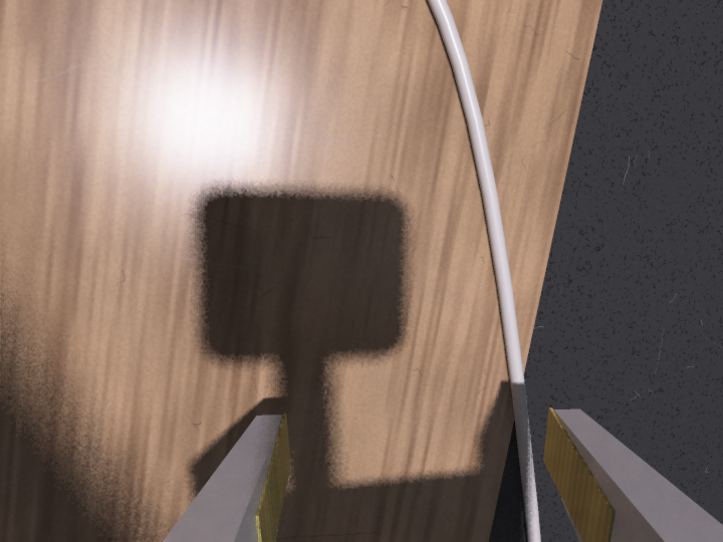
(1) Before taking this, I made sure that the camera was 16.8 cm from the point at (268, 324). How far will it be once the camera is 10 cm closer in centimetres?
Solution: 6.8 cm
